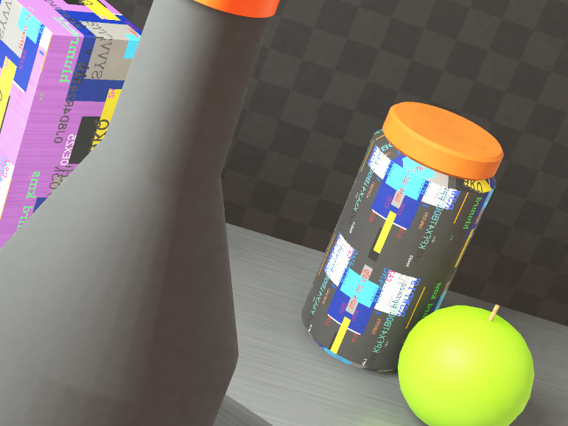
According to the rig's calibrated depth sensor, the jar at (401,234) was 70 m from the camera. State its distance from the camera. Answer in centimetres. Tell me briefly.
Roughly 70.1 cm. The 70 m figure must have the wrong number or unit.
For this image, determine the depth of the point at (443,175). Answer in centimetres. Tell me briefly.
About 68.9 cm from the camera.
